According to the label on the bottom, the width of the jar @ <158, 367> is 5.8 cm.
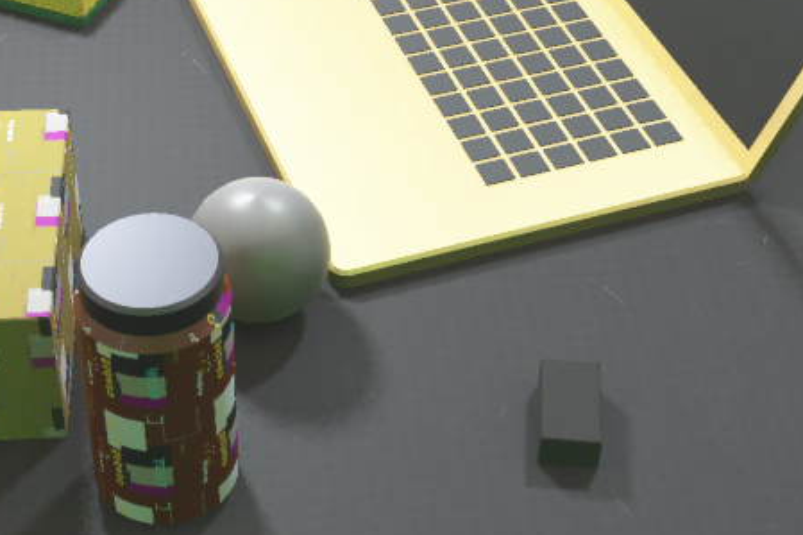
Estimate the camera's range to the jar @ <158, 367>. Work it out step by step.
True size ≈ 5.8 cm, as given
Edges: (82, 372), (234, 365)
Size in pixels = √((234 - 82)² + (372 - 365)²) = 152 px
Focal length ≈ 1730 px
Depth = focal length × true size / size in pixels = 1730 × 5.8 / 152 = 66.0 cm
